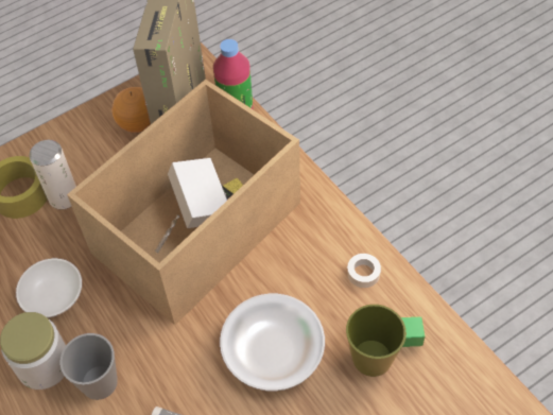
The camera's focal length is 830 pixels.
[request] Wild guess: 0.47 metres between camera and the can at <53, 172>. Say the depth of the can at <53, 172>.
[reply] 1.33 metres.
